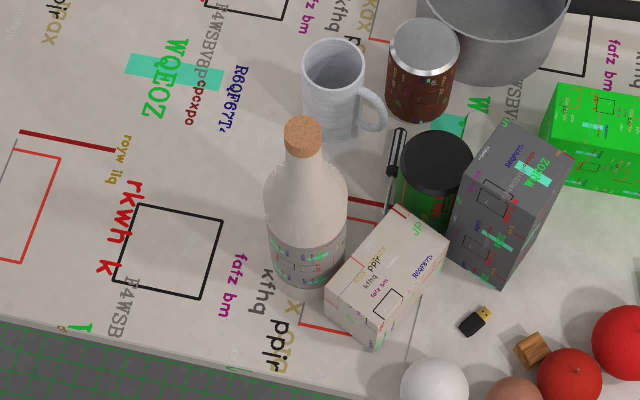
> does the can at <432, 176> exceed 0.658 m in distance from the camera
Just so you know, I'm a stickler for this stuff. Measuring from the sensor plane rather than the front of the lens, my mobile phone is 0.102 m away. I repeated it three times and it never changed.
yes
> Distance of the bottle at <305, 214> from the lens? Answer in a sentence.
The depth of the bottle at <305, 214> is 0.853 m.
